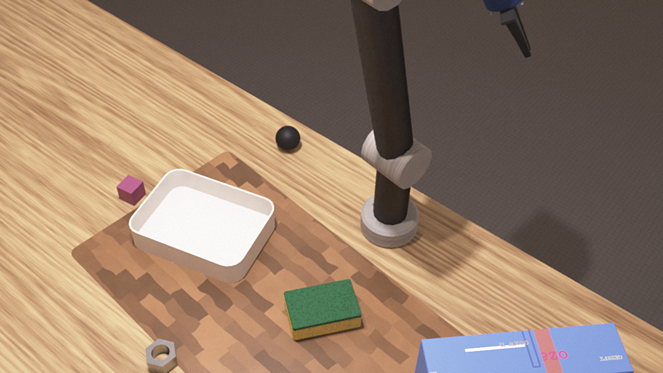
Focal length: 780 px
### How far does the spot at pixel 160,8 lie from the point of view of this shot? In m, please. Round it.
In camera coordinates, the spot at pixel 160,8 has a depth of 2.82 metres.

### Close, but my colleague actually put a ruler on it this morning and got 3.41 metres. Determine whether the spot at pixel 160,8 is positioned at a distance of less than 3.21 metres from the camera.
Nope

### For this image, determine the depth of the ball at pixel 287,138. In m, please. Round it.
Along the camera's viewing axis, the ball at pixel 287,138 is 1.59 metres out.

